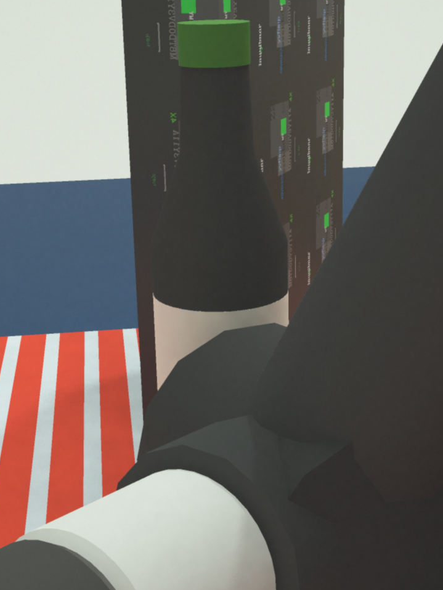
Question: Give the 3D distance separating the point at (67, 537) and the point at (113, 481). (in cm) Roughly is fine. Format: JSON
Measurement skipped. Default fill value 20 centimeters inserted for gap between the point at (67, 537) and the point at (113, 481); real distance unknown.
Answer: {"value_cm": 27}

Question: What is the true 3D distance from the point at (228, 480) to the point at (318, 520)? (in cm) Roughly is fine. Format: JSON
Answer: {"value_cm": 3}

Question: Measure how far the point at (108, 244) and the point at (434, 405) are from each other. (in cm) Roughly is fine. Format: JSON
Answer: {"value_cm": 363}

